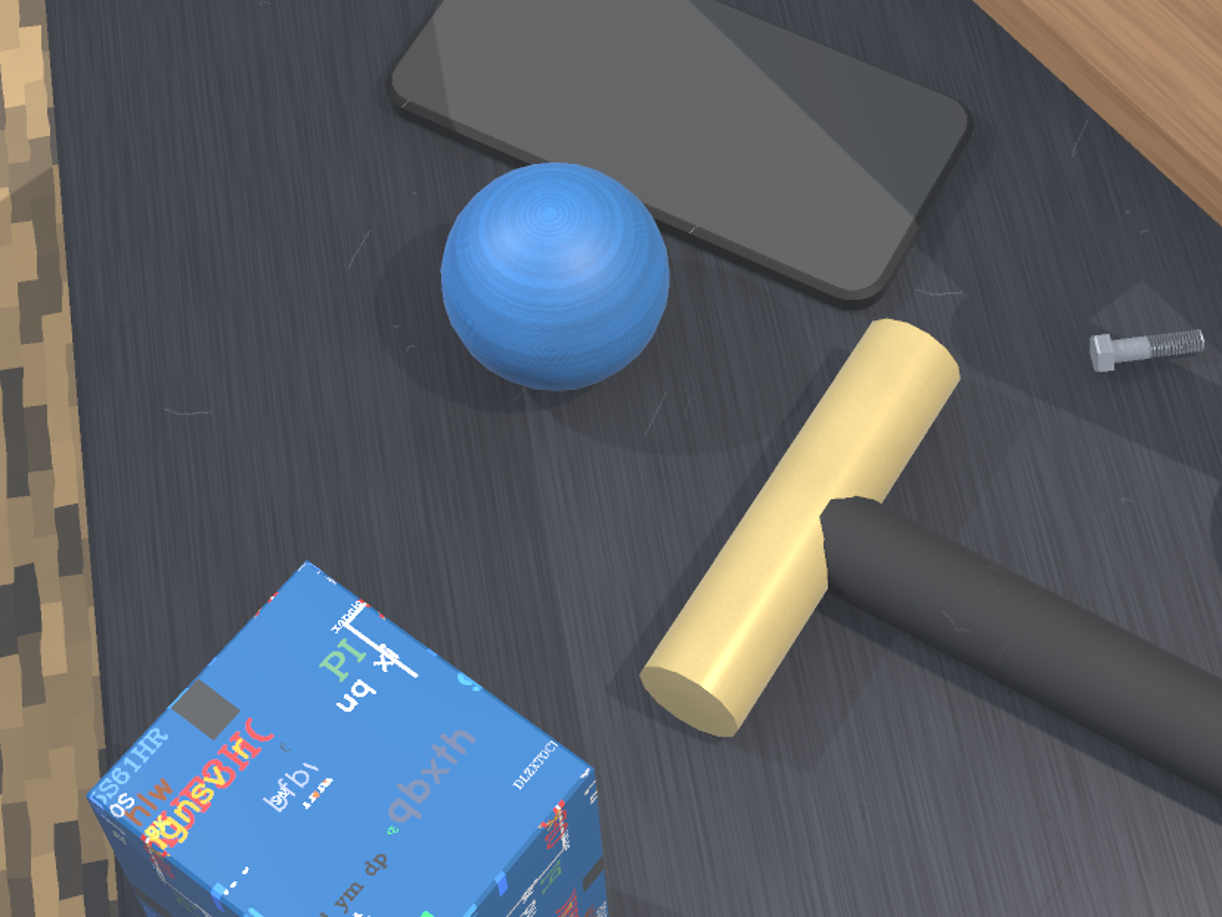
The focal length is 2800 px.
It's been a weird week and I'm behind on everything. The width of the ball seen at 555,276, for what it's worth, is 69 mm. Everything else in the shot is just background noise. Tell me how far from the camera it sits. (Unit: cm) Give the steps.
Actual size = 6.9 cm (as stated)
Edge pixels: (442, 276), (667, 276)
Apparent size = 667 - 442 = 225 px
Depth = focal length * actual size / apparent size = 2800 * 6.9 / 225 = 85.9 cm
